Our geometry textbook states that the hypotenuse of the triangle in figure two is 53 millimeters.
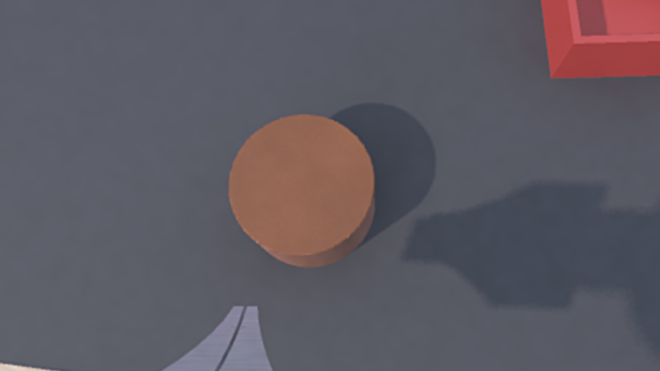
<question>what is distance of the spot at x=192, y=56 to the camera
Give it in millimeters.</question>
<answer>258 millimeters</answer>
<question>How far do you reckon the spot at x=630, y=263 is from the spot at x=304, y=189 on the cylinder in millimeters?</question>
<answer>132 millimeters</answer>
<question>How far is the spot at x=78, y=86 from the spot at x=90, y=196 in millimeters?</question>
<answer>55 millimeters</answer>
